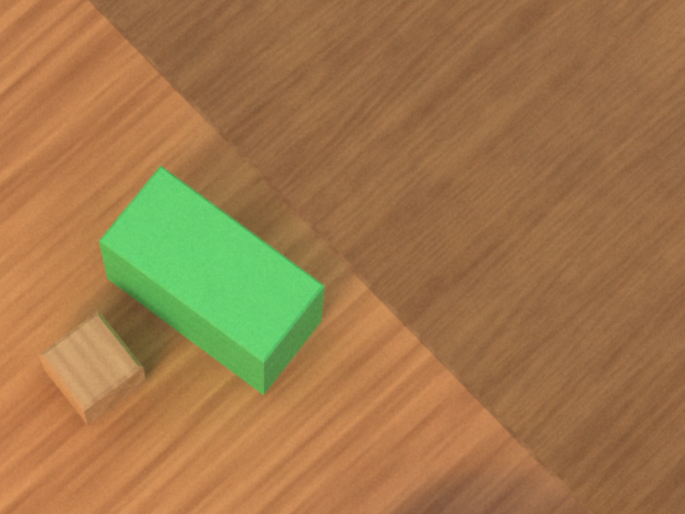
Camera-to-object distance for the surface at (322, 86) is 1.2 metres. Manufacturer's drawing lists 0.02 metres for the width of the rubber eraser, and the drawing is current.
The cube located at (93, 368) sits 0.63 metres from the camera.
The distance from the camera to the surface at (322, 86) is 1.2 metres.
